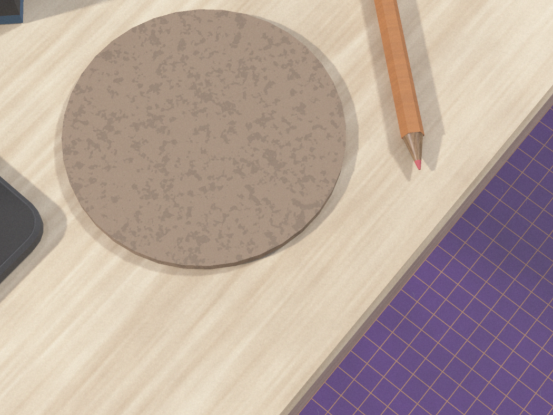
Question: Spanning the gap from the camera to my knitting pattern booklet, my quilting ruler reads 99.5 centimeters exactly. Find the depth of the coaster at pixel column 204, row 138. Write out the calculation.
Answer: Real span ≈ 10.4 cm
Edges: (61, 139), (345, 139)
Span in pixels = 345 - 61 = 284 px
Focal length ≈ 1050 px
Depth = focal length · real span / span in pixels = 1050 · 10.4 / 284 = 38.5 cm
